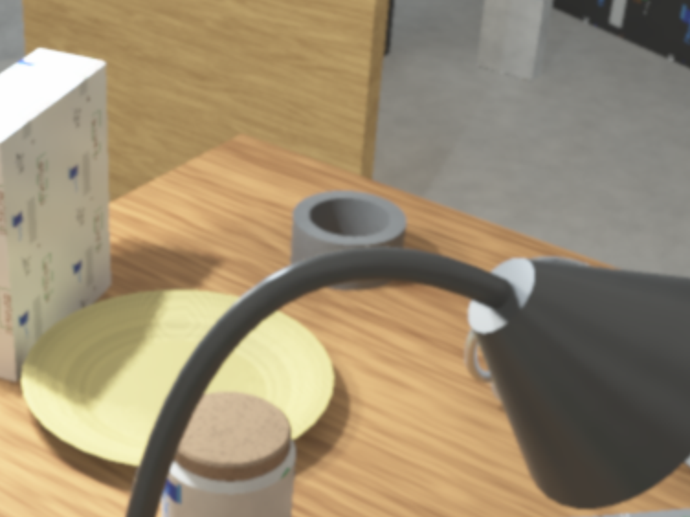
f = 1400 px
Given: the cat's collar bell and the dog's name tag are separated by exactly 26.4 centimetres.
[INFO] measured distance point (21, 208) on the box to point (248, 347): 23 centimetres
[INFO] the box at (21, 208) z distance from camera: 106.2 centimetres
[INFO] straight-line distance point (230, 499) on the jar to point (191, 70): 197.9 centimetres
